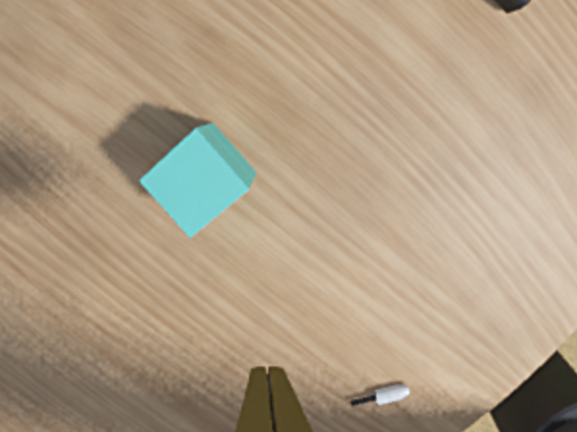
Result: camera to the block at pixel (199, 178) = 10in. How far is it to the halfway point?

5in.

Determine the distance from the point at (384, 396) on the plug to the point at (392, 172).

Approximately 7.7in.

